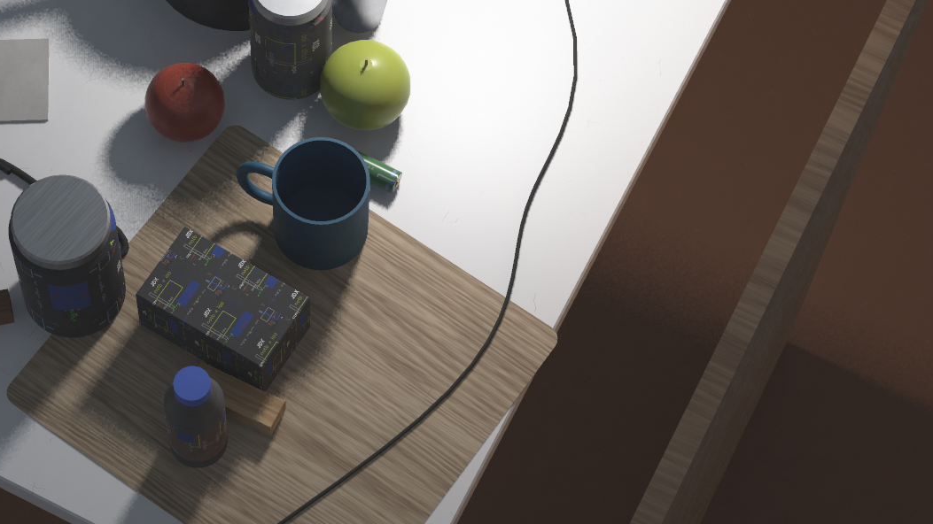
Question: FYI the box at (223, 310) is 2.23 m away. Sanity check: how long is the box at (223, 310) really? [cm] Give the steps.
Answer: Depth = 223.0 cm (given)
Edge pixels: (153, 270), (293, 350)
Size in the image = √((293 - 153)² + (350 - 270)²) = 161 px
Focal length ≈ 2590 px
Actual size = depth · size in the image / focal length = 223.0 · 161 / 2590 = 13.9 cm
